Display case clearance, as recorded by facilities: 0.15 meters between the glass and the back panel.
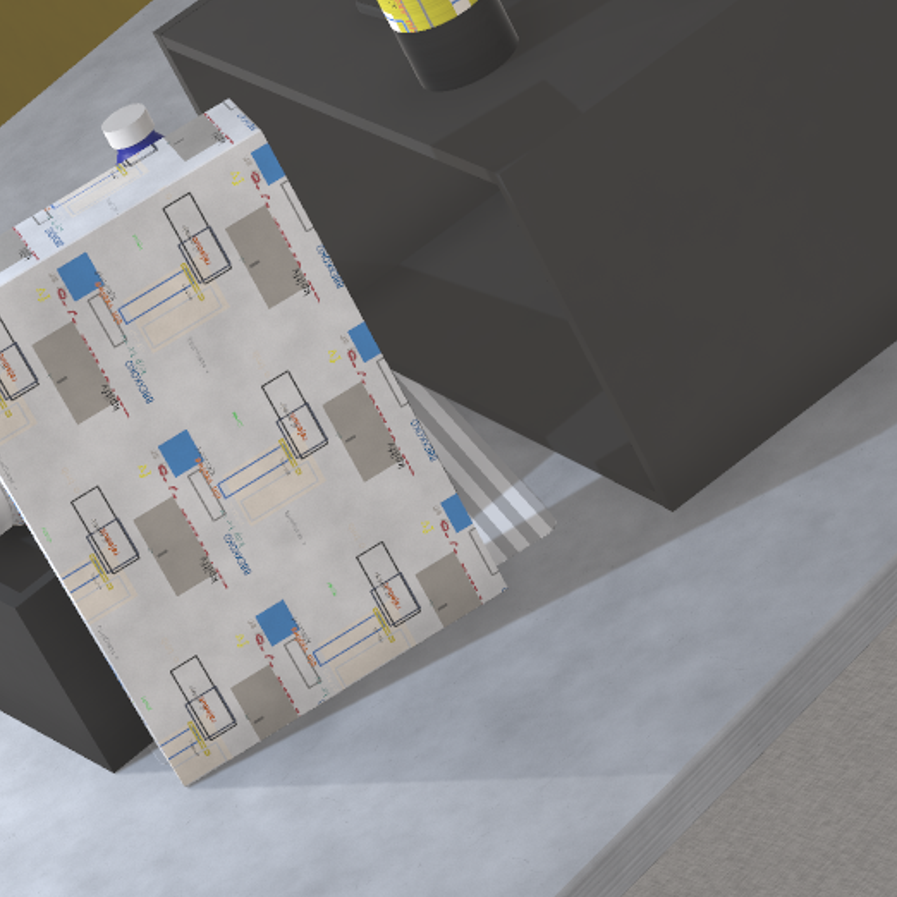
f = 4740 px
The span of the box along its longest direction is 0.32 meters.
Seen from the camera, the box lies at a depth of 2.52 meters.
